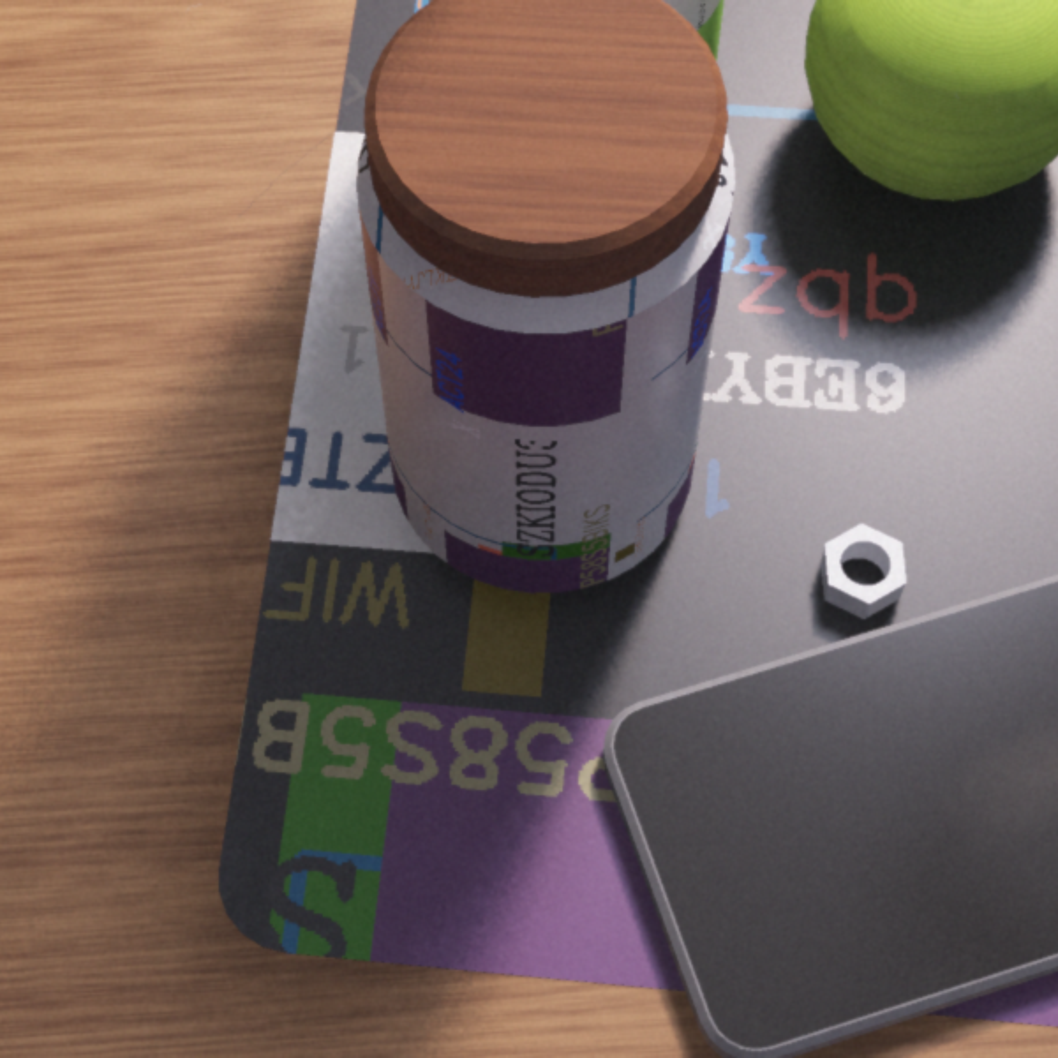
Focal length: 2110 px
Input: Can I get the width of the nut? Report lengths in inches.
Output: 0.7 in
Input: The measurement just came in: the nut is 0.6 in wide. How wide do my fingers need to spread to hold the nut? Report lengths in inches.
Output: 0.6 in
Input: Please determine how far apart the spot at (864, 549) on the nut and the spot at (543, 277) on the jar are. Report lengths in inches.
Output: 4.5 in
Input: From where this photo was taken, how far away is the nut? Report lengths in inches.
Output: 14.9 in
